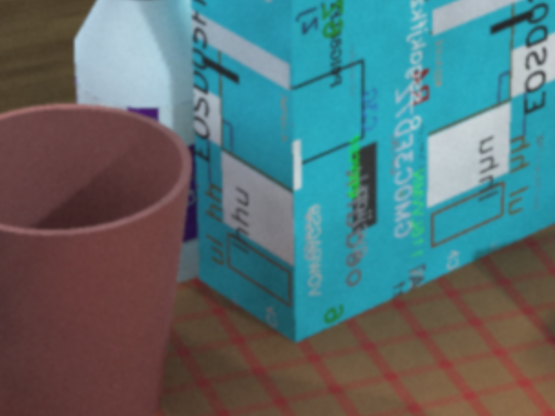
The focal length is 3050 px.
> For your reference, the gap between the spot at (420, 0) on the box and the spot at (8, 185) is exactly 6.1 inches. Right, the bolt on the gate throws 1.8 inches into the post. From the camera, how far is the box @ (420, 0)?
41.3 inches
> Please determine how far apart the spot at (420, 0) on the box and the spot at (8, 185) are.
6.1 inches
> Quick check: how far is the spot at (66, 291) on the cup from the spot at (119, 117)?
3.1 inches
